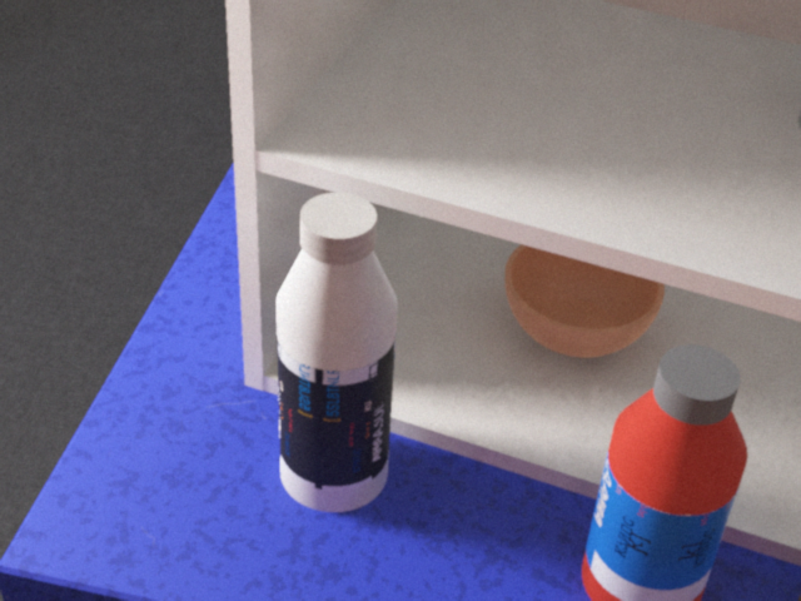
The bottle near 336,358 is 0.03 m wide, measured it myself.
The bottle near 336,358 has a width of 0.03 m.
